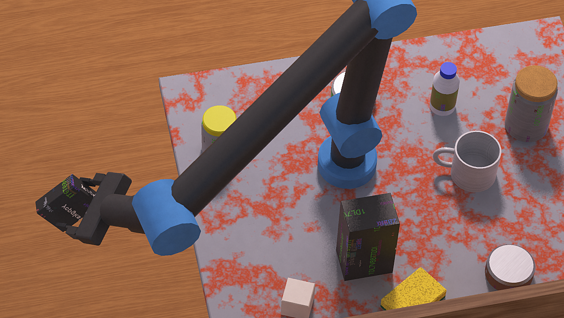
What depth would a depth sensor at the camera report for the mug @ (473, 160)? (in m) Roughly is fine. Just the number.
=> 3.1
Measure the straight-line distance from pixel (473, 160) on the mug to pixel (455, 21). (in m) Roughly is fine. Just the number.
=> 1.3
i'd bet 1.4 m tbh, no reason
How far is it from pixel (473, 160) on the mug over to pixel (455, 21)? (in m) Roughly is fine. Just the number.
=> 1.3
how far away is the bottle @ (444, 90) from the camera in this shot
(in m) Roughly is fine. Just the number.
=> 3.1
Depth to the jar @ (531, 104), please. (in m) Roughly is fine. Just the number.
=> 3
